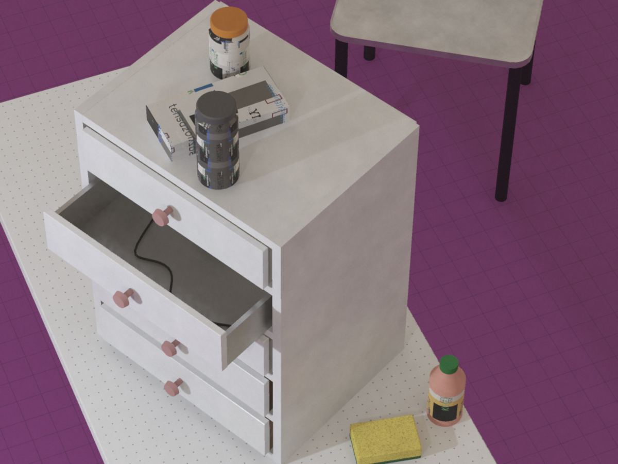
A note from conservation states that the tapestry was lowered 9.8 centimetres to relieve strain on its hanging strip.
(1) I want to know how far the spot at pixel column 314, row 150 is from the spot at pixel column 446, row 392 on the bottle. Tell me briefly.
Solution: Estimated: 51 centimetres.
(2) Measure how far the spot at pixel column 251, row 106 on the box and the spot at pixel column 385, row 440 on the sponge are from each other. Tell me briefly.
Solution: The distance is about 63 centimetres.
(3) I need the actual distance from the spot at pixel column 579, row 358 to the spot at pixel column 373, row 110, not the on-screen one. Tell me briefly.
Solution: approx 157 centimetres
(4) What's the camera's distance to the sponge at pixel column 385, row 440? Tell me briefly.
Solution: Around 354 centimetres.
